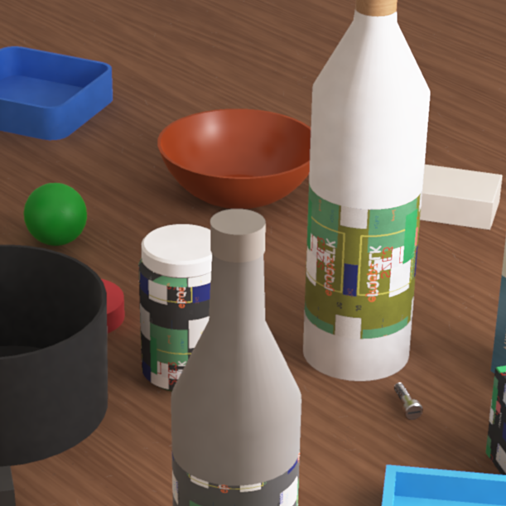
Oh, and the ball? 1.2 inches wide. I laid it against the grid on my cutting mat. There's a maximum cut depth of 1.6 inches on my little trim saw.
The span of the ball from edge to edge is 1.2 inches.
